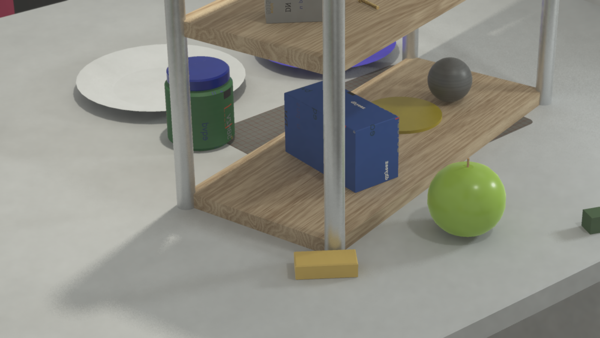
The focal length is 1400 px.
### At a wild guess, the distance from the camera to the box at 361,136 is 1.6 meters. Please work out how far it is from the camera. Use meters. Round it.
1.5

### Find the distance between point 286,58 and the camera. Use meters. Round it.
1.4

